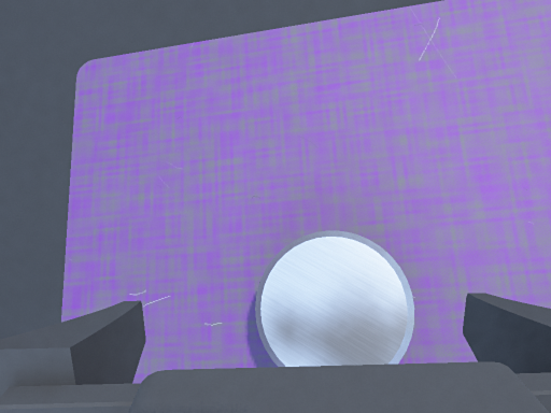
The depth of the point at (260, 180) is 283 mm.
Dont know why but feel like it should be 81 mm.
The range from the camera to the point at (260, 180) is 283 mm.
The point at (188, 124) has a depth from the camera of 303 mm.
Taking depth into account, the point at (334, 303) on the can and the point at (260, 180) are 100 mm apart.
